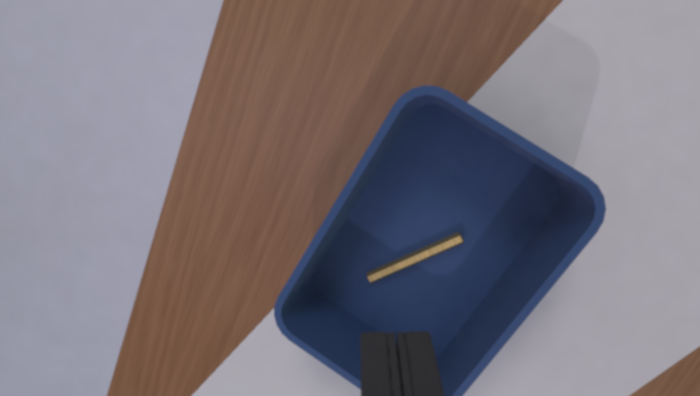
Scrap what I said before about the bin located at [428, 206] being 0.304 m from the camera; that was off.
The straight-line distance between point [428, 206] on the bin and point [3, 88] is 1.316 m.
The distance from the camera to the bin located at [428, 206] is 0.284 m.
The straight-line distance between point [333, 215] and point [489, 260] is 0.122 m.
